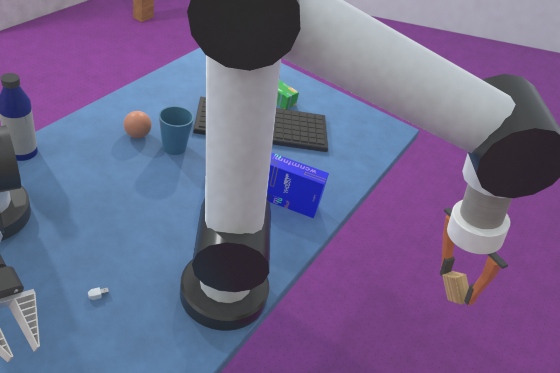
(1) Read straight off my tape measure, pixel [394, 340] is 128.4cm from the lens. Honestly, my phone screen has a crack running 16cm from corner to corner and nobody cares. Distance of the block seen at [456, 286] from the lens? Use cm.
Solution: It's 67.4cm away.
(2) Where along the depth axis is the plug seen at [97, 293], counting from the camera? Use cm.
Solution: 66cm from the camera.
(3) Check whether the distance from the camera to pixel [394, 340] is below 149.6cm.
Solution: yes
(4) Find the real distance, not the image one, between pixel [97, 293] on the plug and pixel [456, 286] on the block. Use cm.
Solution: 42.9cm
